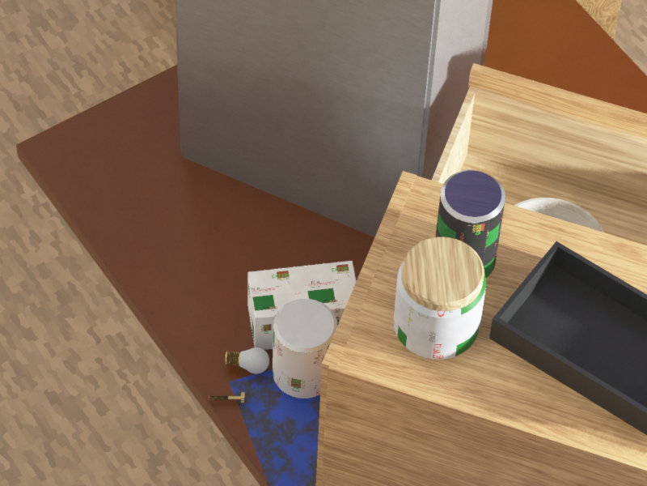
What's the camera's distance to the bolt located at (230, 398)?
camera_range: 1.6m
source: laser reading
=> 1.6m.
